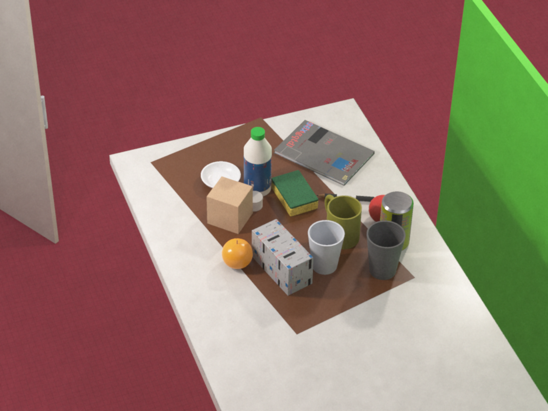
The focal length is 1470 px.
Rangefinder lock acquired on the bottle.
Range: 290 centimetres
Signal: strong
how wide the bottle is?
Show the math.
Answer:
Distance from the camera ≈ 290.0 cm (your figure)
Opposite edges: (244, 161), (271, 161)
Apparent span = 271 - 244 = 27 px
Real span = distance from the camera · apparent span / focal length = 290.0 · 27 / 1470 = 5.3 cm
